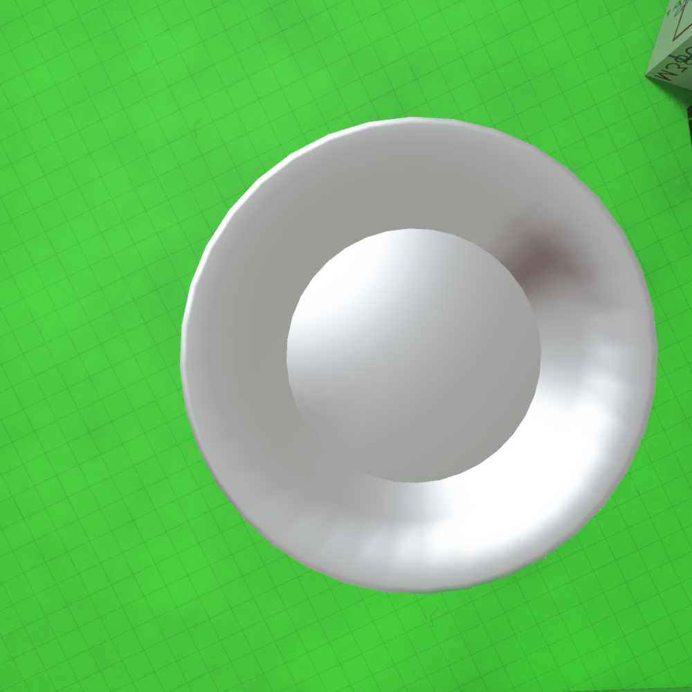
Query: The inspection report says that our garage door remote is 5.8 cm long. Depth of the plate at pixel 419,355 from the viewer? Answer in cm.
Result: 26.8 cm.
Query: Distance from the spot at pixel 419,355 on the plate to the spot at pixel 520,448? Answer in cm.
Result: 6.5 cm.
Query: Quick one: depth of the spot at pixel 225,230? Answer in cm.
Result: 24.8 cm.
